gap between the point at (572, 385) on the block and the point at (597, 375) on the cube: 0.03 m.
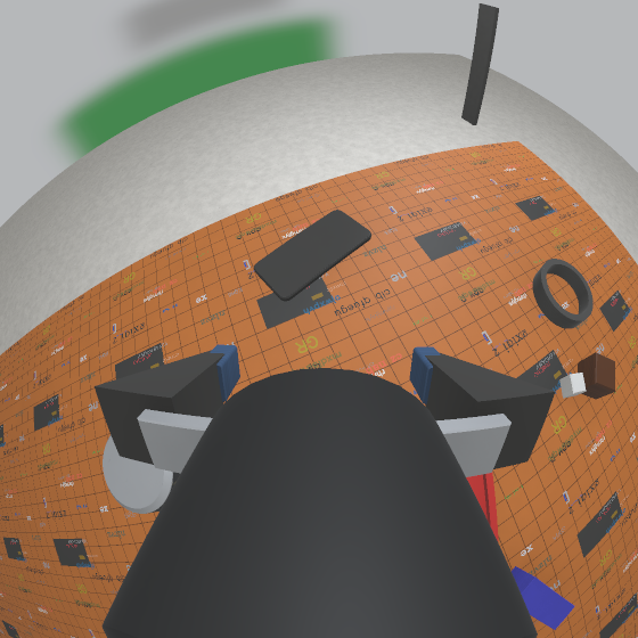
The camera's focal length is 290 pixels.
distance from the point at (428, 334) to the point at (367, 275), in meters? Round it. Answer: It comes to 0.09 m.
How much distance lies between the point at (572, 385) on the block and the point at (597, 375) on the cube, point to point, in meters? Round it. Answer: I get 0.03 m.
